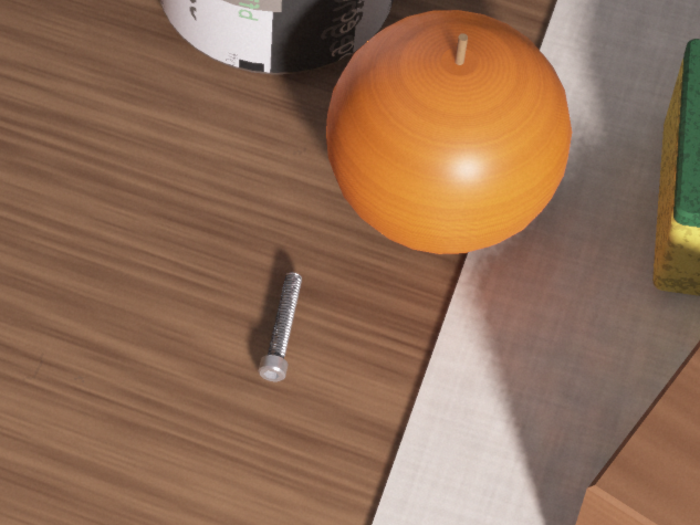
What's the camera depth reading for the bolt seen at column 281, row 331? 25 inches
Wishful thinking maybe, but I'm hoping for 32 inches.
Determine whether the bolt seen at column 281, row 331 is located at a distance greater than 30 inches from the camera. No
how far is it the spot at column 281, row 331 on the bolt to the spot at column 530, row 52 4 inches
